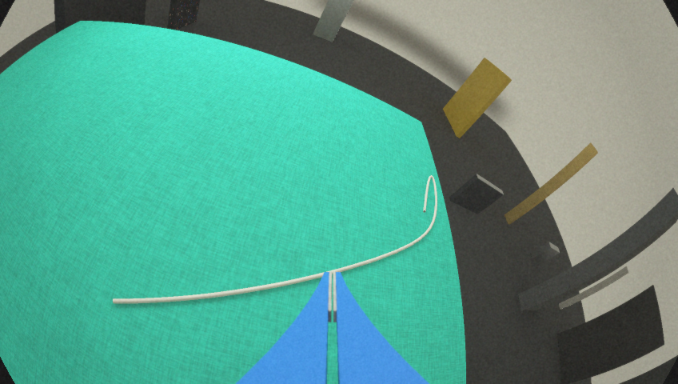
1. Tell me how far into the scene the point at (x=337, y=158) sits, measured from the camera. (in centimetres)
Roughly 33.3 cm.
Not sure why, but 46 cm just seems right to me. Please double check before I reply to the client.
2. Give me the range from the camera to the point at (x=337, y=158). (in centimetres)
Roughly 33.3 cm.
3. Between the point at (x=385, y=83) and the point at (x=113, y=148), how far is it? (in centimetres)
Roughly 264.2 cm.
